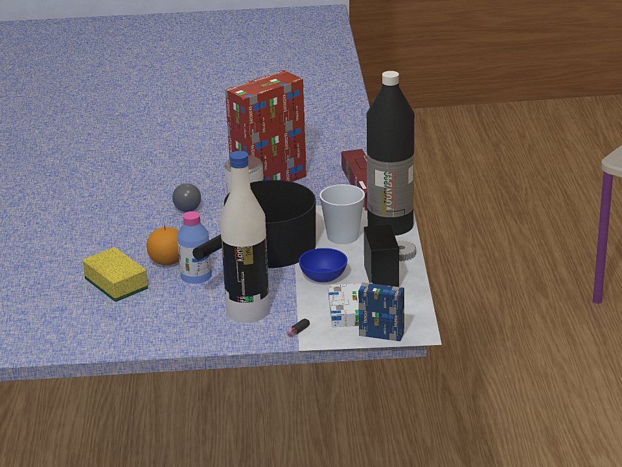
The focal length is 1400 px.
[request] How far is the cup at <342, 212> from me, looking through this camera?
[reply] around 2.57 m
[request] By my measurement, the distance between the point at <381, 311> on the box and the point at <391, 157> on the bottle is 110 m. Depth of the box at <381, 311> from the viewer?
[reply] around 2.31 m
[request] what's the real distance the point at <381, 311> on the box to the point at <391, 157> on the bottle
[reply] That 110 m doesn't fit this picture. I'd estimate 0.37 m.
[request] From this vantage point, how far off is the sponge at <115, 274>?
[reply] around 2.47 m
